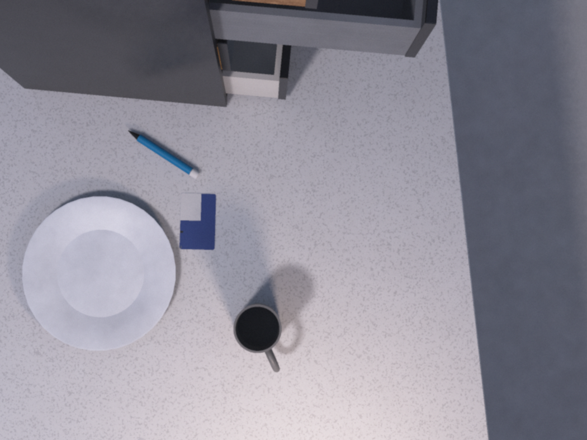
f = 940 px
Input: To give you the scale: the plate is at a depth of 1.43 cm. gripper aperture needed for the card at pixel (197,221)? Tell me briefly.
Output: My estimate is 0.05 m.
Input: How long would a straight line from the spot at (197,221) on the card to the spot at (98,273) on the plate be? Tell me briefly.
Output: They're about 0.17 m apart.
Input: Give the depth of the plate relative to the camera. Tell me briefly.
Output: That 1.43 cm doesn't fit this picture. I'd estimate 1.43 m.
